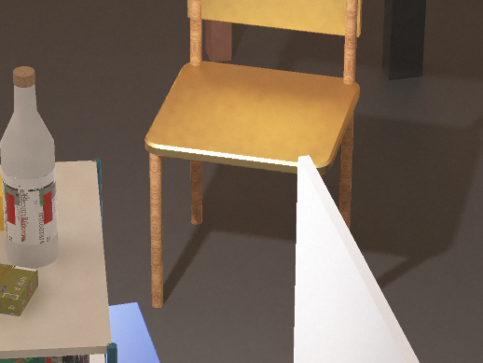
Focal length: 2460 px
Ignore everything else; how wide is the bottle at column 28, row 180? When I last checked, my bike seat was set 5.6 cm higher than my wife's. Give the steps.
Depth ≈ 344.4 cm
Opposite edges: (1, 168), (54, 166)
Size in pixels = √((54 - 1)² + (168 - 166)²) = 53 px
Real size = depth × size in pixels / focal length = 344.4 × 53 / 2460 = 7.4 cm
